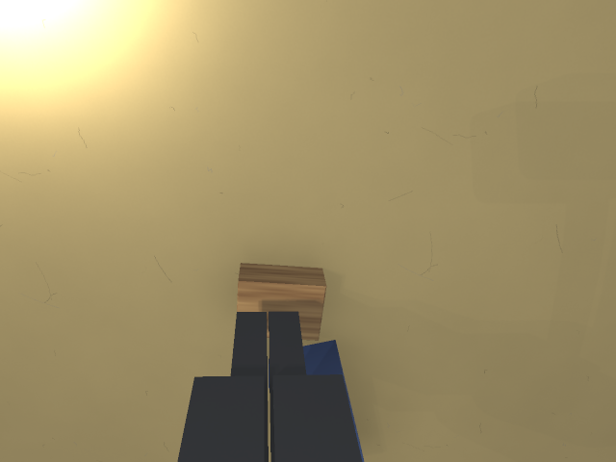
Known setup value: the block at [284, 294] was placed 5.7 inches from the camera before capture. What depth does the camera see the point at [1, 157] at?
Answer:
5.1 inches
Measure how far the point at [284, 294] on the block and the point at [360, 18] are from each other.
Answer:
3.5 inches
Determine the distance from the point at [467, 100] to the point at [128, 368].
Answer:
6.4 inches
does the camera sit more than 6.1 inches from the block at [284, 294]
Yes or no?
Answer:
no
